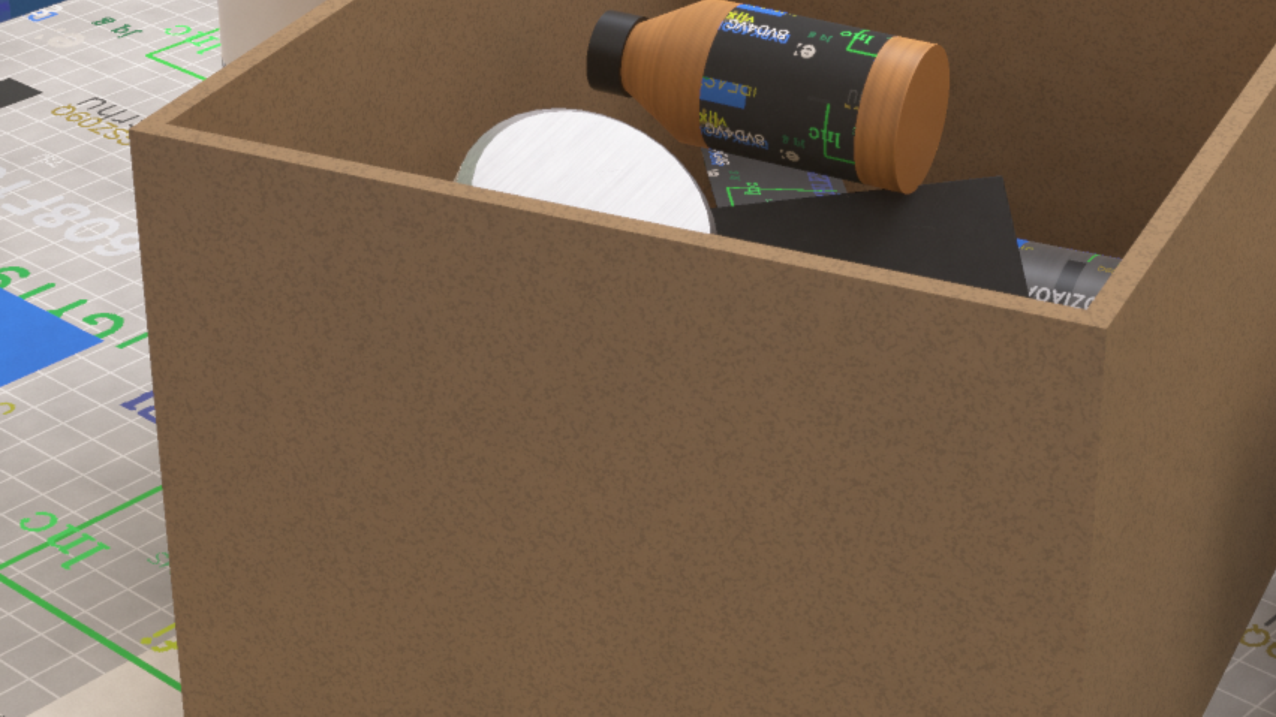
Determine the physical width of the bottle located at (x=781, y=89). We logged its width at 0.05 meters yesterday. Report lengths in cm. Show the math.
True size = 5.0 cm (from the question)
Answer: 5.0 cm
